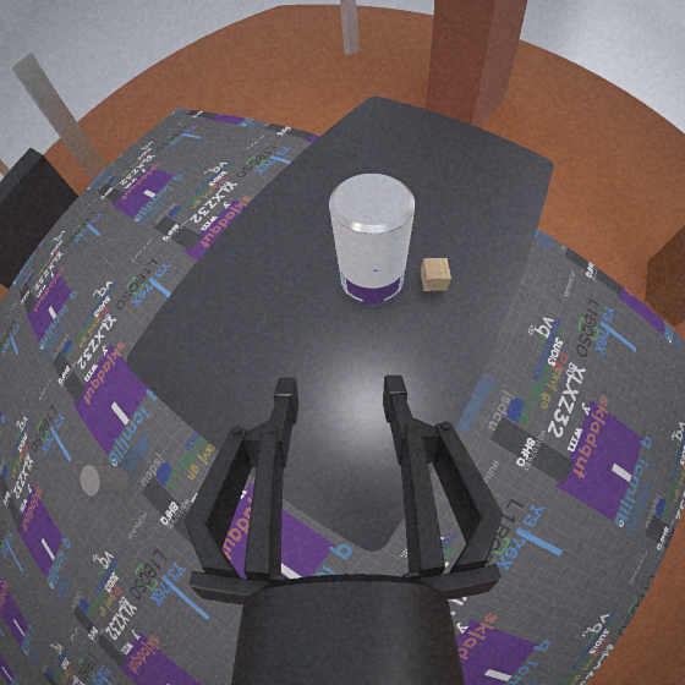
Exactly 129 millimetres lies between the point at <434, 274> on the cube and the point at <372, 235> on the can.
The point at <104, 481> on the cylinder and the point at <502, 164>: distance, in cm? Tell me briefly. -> Straight line: 74.4 centimeters.
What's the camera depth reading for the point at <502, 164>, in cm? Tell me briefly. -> It's 46 centimeters away.
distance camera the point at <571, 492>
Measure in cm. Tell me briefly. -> The camera is 28.3 centimeters from the point at <571, 492>.
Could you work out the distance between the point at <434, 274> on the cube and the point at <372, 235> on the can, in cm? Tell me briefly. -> 12.9 centimeters
